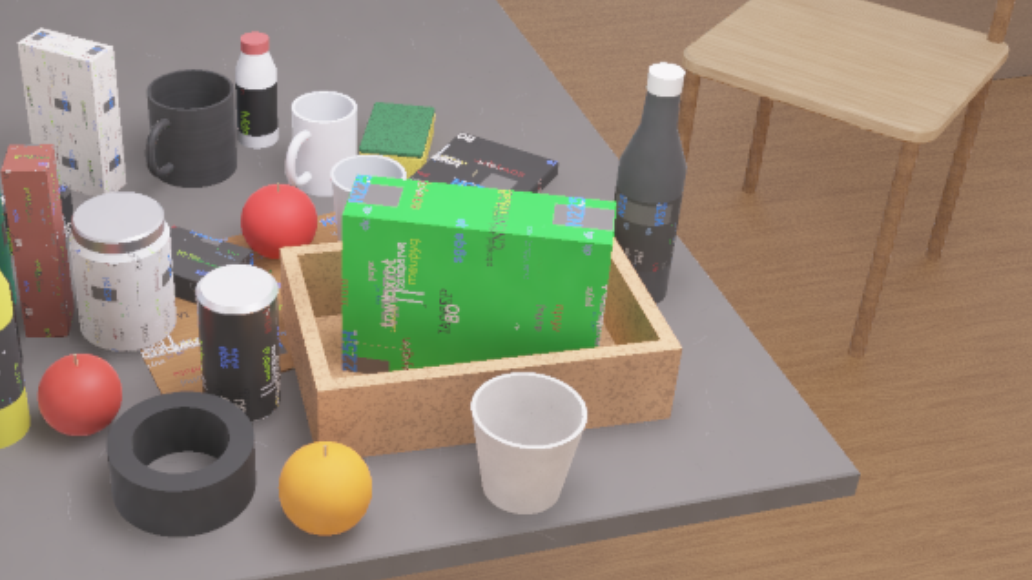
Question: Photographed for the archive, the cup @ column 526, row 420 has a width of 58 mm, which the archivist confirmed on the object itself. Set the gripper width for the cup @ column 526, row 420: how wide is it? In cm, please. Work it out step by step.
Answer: Real size ~ 5.8 cm (as stated)
No estimate is needed, so the answer is 5.8 cm.
